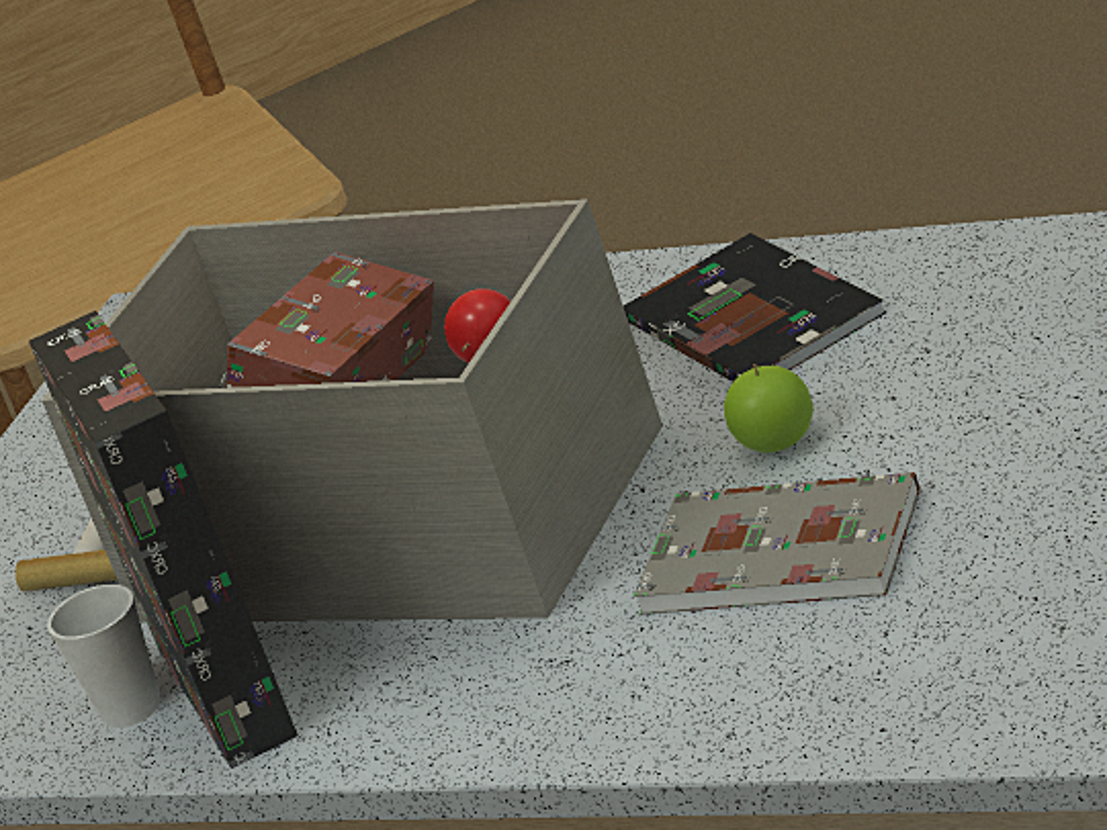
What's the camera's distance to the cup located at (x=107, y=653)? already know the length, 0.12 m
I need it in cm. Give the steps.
True size = 12.0 cm (as stated)
Edge pixels: (79, 594), (150, 713)
Apparent size = √((150 − 79)² + (713 − 594)²) = 139 px
Focal length ≈ 3680 px
Depth = focal length × true size / apparent size = 3680 × 12.0 / 139 = 317.7 cm
